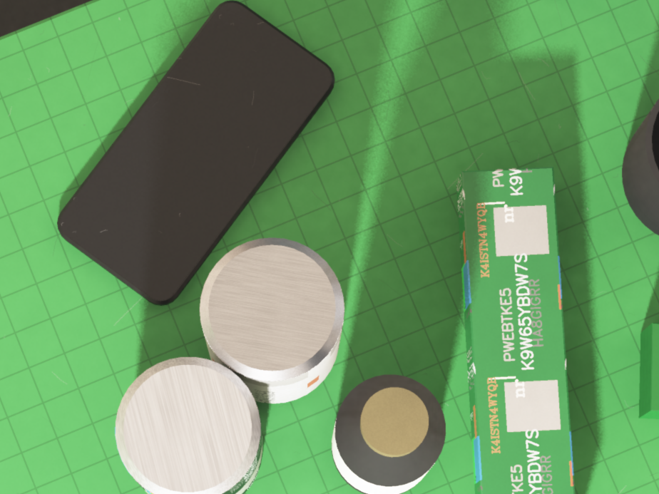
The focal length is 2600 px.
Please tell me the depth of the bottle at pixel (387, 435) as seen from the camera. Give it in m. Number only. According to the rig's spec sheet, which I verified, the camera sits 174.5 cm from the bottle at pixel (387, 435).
1.745

